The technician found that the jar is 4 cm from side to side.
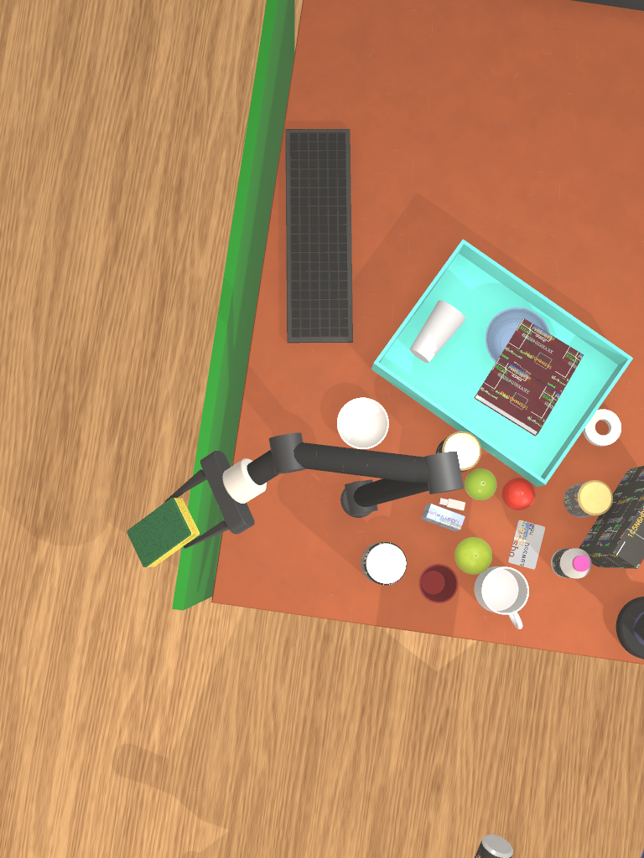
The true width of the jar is 4 cm.
